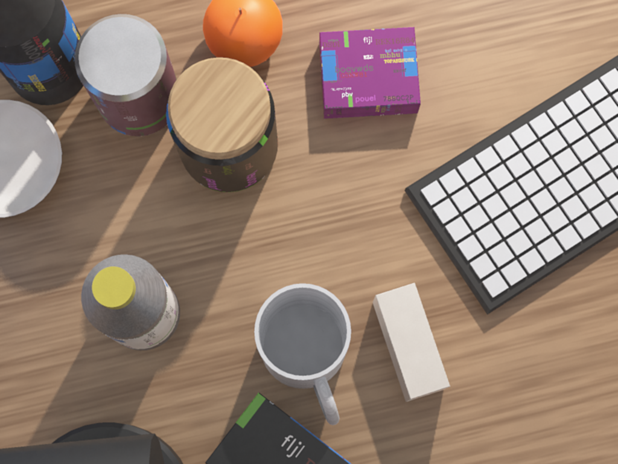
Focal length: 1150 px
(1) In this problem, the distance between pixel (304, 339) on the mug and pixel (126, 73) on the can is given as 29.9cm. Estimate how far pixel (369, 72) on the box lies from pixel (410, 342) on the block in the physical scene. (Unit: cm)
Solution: It comes to 26.6cm.
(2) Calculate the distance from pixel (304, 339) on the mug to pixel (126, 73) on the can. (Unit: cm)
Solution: 29.9cm
